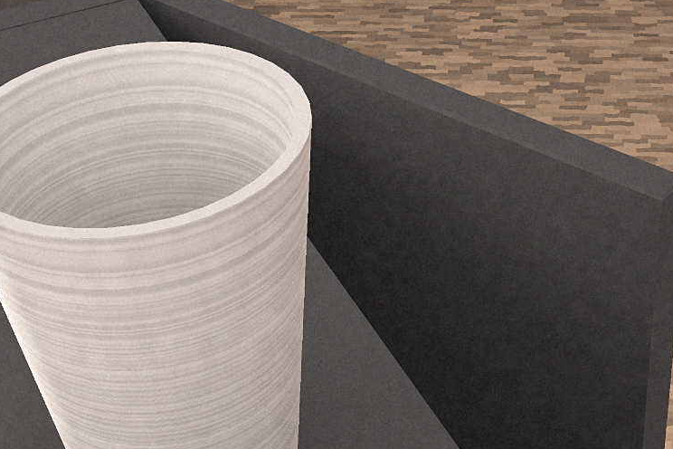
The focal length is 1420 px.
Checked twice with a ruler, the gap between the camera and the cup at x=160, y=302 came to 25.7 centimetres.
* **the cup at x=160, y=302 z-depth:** 25.7 centimetres
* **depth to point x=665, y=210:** 40.1 centimetres
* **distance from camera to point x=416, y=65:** 316.2 centimetres
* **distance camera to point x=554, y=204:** 42.8 centimetres
